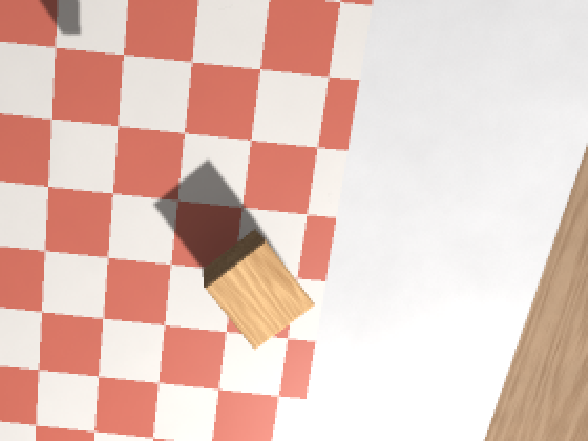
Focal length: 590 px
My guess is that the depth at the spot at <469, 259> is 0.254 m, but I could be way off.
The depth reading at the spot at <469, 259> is 0.343 m.
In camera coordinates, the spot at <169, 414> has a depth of 0.323 m.
